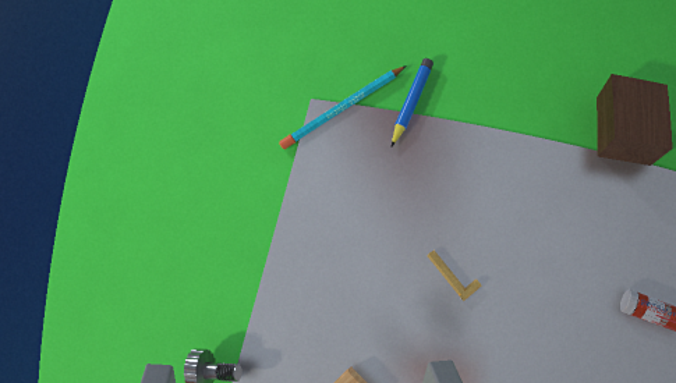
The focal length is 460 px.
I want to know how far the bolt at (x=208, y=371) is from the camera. About 357 millimetres
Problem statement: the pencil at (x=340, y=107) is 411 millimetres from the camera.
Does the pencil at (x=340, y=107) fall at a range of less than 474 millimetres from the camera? Yes
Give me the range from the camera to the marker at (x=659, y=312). About 297 millimetres
